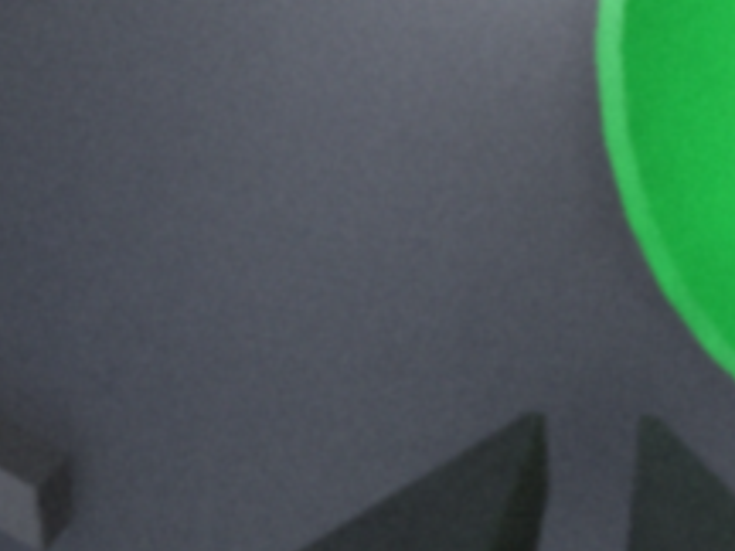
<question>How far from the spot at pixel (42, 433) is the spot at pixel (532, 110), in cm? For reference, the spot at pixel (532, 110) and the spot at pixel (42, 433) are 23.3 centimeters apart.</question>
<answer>23.3</answer>
